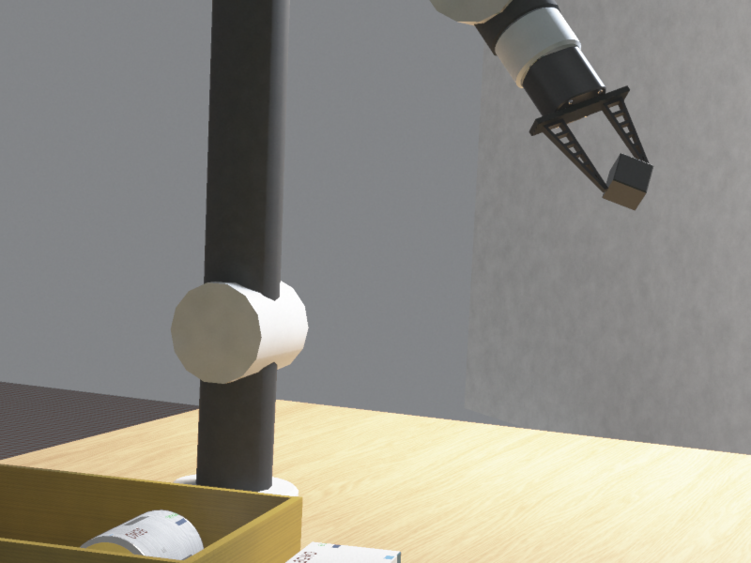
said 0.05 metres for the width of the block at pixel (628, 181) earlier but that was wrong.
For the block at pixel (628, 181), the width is 0.04 metres.
